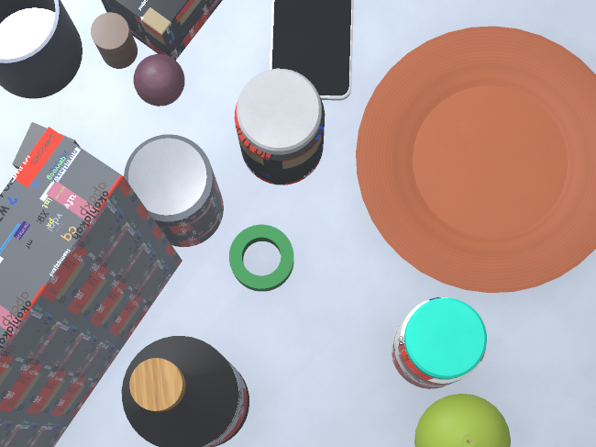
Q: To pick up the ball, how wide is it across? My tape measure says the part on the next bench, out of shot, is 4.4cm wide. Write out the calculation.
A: Distance ≈ 95.0 cm
Edge pixels: (134, 80), (184, 80)
Size in pixels = 184 − 134 = 50 px
Focal length ≈ 1150 px
Physical size = distance × size in pixels / focal length = 95.0 × 50 / 1150 = 4.1 cm
